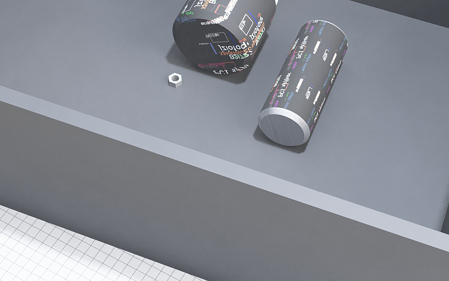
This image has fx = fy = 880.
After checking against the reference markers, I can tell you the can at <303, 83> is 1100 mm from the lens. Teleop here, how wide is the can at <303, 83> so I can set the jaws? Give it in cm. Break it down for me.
Distance from the camera ≈ 110.0 cm (given)
Edge pixels: (280, 71), (327, 94)
Span in the image = √((327 − 280)² + (94 − 71)²) = 52 px
True span = distance from the camera × span in the image / focal length = 110.0 × 52 / 880 = 6.5 cm
